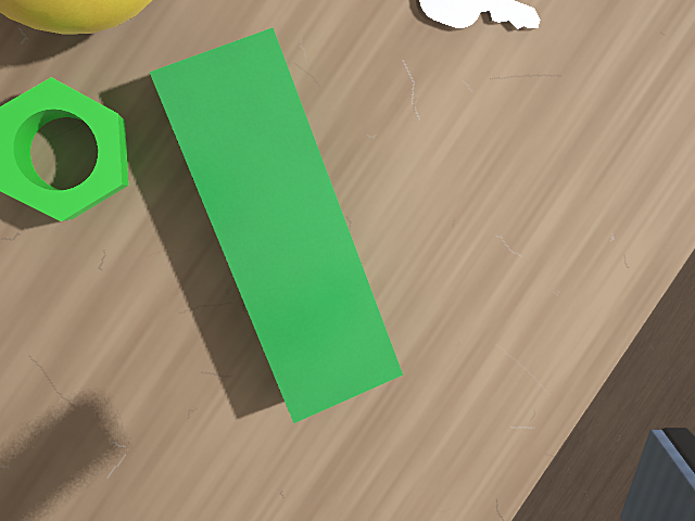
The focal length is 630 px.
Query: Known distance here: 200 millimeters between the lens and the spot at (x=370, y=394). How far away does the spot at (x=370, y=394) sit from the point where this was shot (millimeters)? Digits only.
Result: 200
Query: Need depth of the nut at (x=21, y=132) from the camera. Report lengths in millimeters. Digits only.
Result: 157
